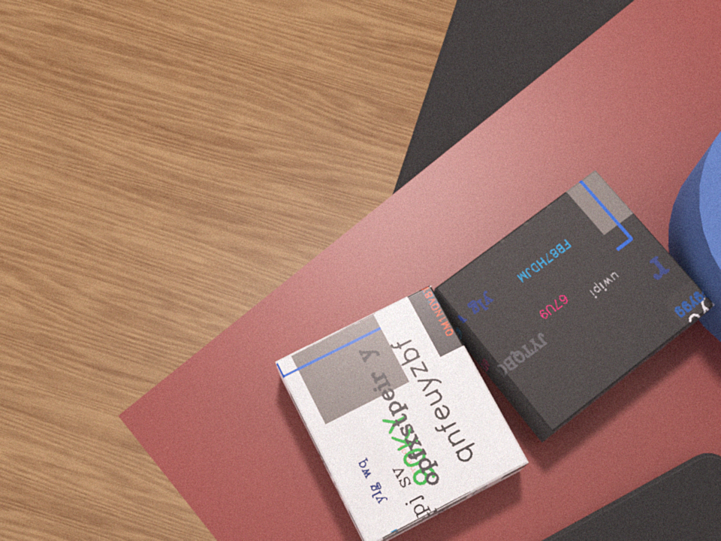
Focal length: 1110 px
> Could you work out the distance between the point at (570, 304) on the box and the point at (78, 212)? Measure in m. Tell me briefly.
1.037 m or so.
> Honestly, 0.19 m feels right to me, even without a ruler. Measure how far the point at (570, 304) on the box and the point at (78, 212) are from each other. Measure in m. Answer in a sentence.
I'd say 1.037 m.
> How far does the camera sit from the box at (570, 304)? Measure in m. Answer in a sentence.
The depth is 0.455 m.
